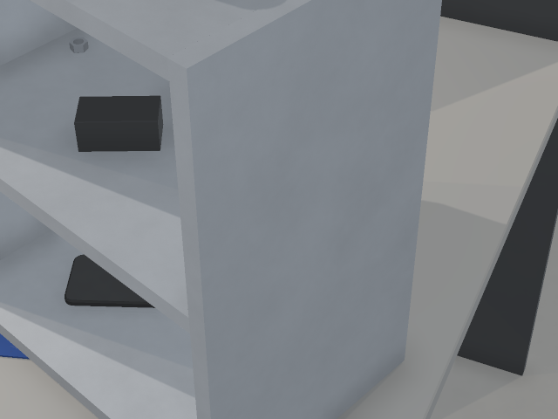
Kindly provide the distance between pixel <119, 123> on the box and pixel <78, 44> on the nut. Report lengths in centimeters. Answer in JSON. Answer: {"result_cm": 17.4}
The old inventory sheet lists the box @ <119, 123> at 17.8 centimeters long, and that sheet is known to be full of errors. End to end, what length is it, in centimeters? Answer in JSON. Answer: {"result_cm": 7.6}
